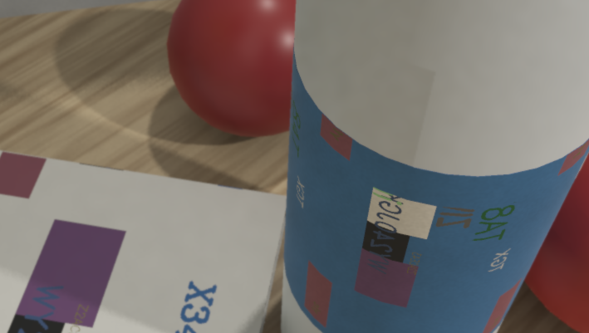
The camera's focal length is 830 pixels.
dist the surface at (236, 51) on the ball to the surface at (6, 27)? 122 mm
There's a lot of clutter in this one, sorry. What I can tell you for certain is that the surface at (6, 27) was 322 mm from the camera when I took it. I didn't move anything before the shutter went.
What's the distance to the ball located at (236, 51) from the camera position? 249 mm
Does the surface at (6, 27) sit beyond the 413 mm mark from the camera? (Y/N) N
